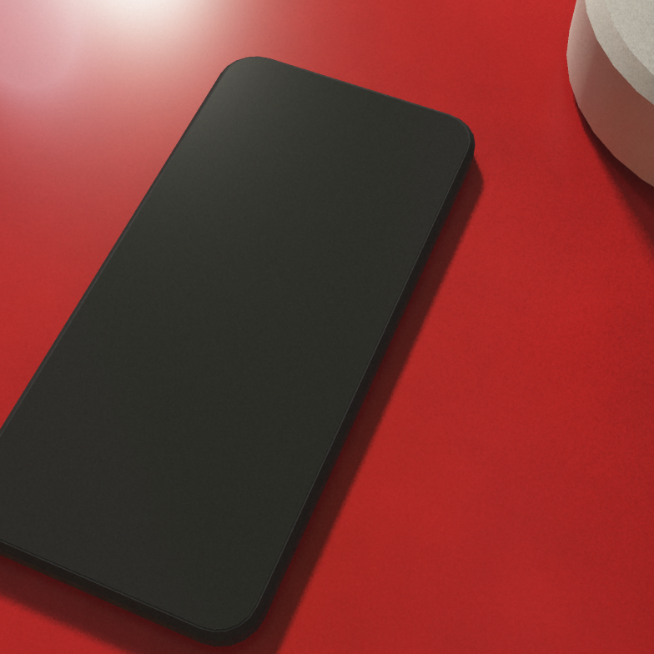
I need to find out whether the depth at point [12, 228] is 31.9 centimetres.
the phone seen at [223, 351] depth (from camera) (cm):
28.6
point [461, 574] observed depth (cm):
26.6
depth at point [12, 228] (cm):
31.6
